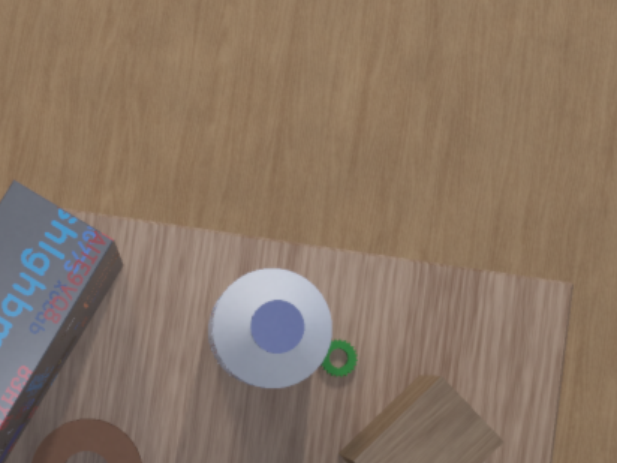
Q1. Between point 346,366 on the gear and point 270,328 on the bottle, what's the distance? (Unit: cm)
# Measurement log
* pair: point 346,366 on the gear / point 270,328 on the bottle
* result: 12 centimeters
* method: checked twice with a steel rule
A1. 12

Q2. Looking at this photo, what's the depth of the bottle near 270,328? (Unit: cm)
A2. 73.9

